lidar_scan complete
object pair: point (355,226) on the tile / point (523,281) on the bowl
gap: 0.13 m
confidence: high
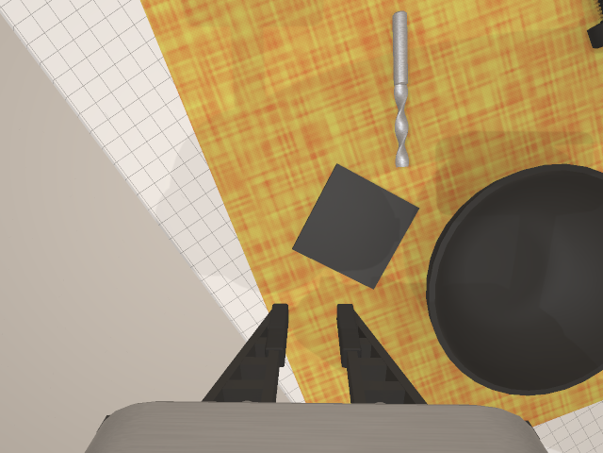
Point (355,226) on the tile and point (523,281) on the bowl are 0.13 m apart.
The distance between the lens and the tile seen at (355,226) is 0.23 m.
